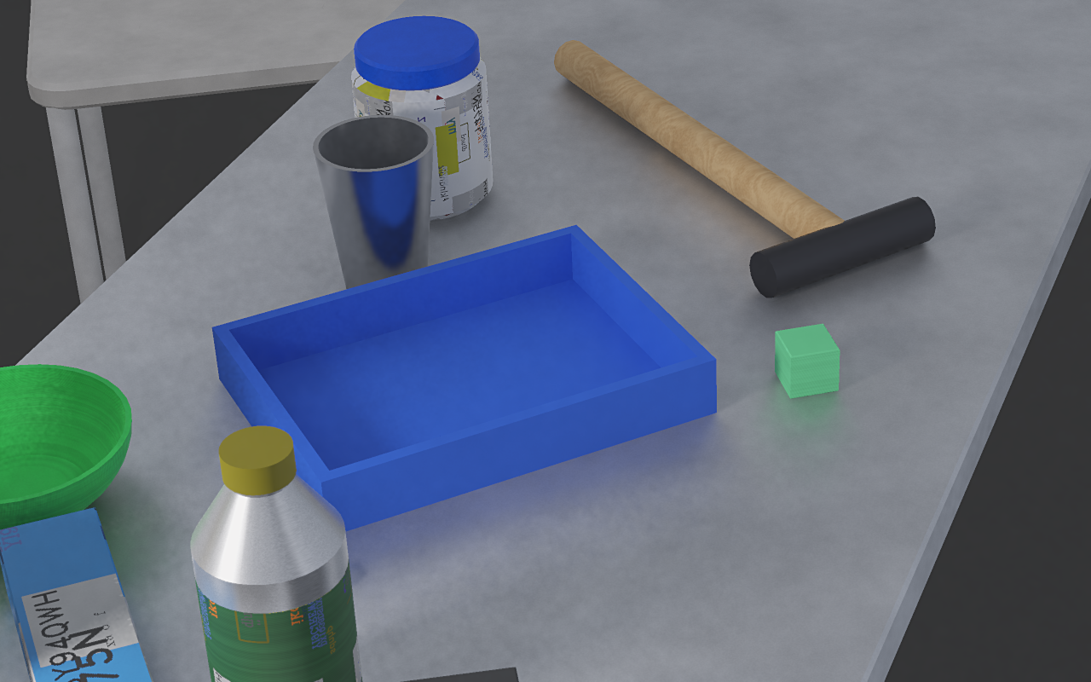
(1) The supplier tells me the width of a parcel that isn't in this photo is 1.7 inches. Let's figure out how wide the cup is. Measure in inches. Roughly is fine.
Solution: Around 2 inches.
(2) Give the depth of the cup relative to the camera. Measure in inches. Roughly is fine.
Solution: Around 49 inches.
